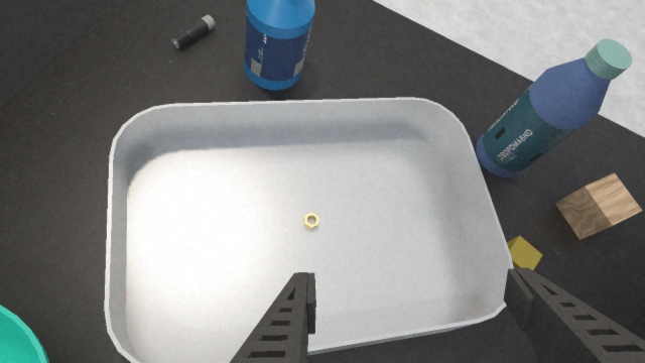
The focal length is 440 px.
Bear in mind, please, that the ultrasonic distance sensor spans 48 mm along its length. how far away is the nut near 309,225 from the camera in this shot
approximately 395 mm
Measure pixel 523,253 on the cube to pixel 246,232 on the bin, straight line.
approximately 256 mm
